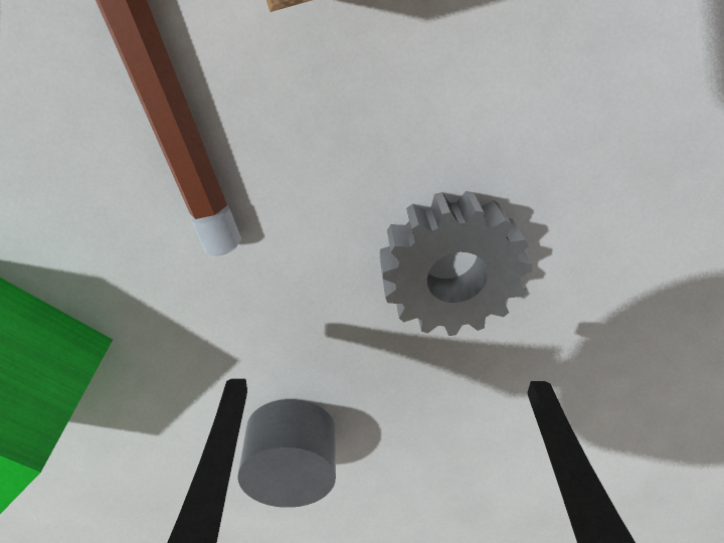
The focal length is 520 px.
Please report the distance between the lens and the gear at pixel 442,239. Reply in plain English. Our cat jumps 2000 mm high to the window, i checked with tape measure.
In camera coordinates, the gear at pixel 442,239 has a depth of 119 mm.

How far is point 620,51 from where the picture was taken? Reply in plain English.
Along the camera's viewing axis, point 620,51 is 108 mm out.

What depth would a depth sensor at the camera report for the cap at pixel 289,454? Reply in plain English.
The z-distance from the camera to the cap at pixel 289,454 is 146 mm.

